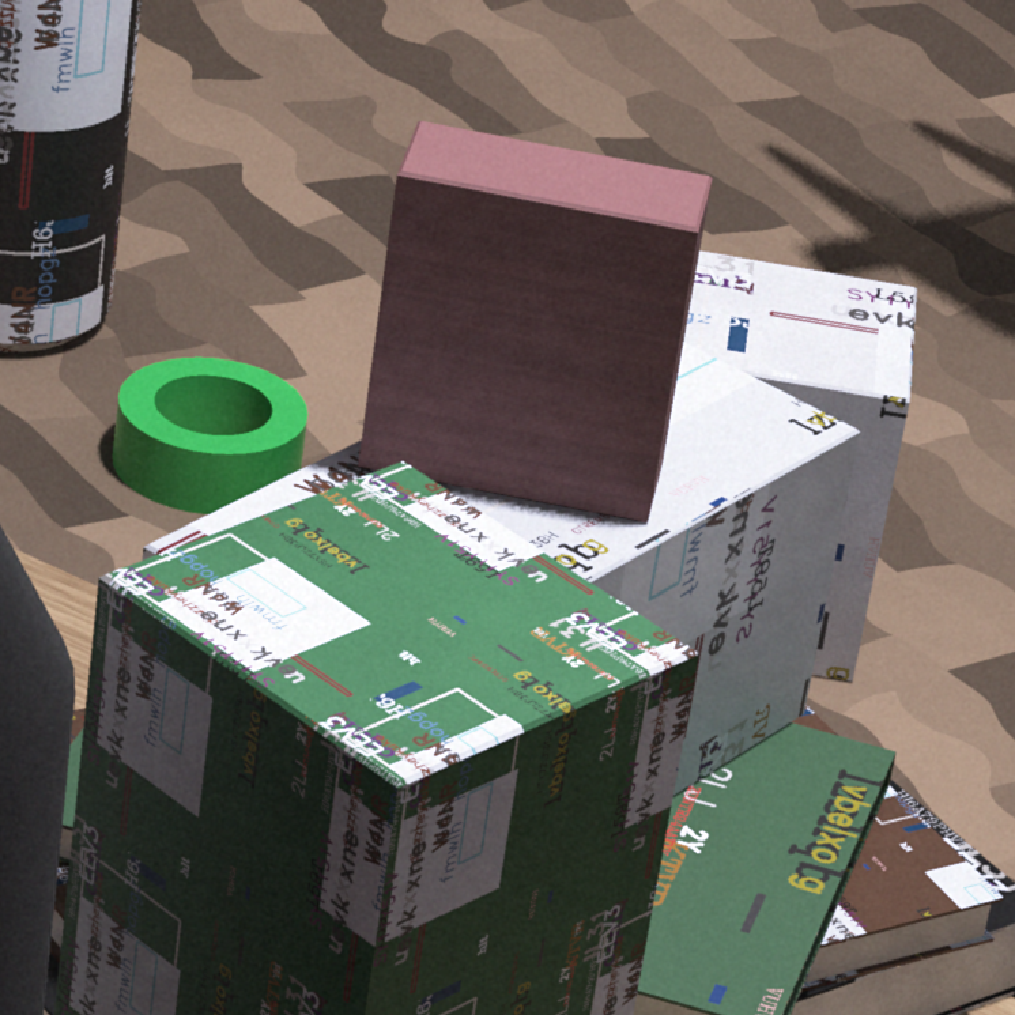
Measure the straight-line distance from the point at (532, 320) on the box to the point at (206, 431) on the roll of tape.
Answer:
29.5 cm
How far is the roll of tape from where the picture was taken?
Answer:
126.6 cm
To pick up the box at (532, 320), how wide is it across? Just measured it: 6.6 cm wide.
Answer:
6.6 cm
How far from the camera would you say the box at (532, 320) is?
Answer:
99.4 cm
